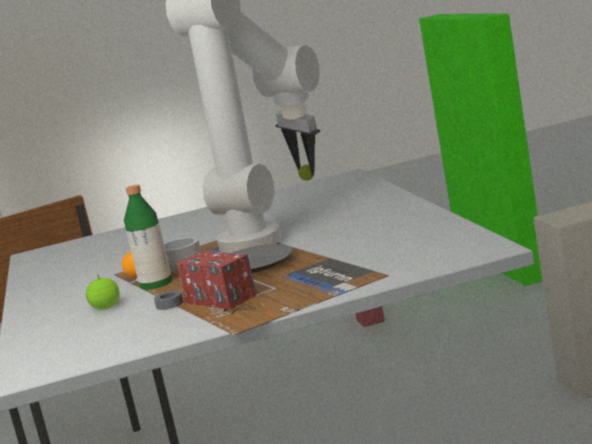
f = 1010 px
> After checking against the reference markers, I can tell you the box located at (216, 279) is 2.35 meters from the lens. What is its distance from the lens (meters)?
2.35 meters
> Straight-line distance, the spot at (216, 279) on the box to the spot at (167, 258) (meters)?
0.44 meters
